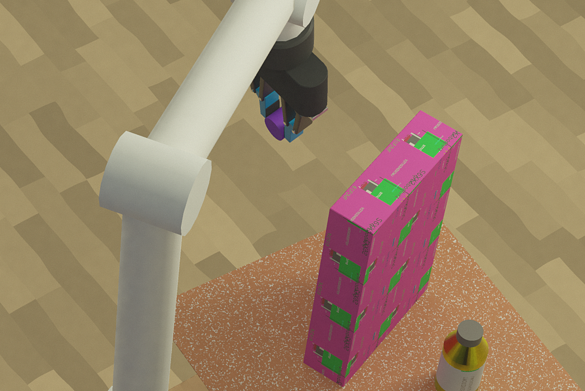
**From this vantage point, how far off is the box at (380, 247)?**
2.56m

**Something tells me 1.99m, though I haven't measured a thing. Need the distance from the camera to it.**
2.56m

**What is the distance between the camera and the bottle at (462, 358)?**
2.67m

